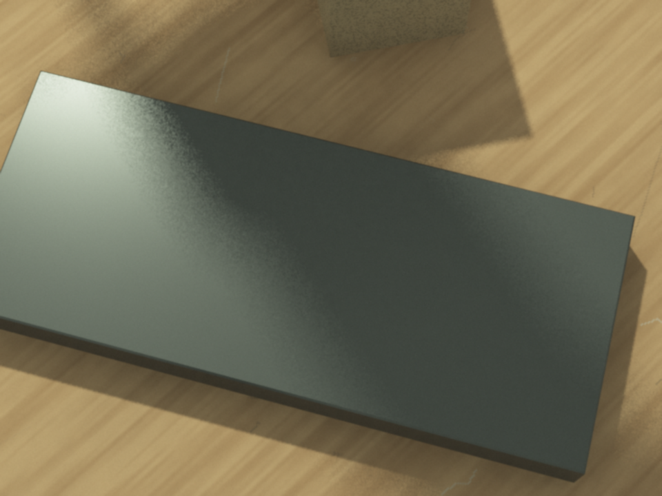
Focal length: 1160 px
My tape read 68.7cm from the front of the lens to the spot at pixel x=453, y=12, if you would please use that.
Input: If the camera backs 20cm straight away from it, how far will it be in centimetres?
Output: 88.7cm
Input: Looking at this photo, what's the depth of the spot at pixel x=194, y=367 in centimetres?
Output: 61.1cm
